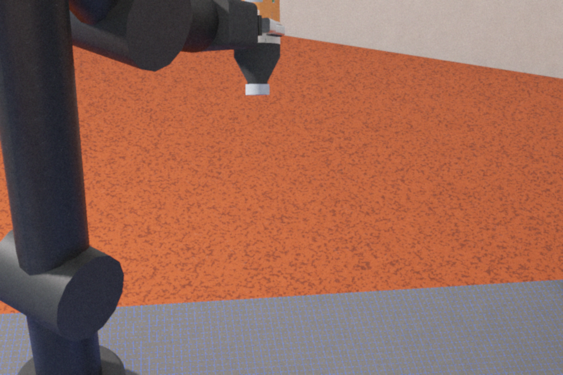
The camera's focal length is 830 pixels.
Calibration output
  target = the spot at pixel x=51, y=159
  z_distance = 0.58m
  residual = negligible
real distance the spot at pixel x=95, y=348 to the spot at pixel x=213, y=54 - 1.98m
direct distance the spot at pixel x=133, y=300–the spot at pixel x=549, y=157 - 1.143m
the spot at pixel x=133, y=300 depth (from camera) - 1.591m
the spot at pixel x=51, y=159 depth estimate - 0.58m
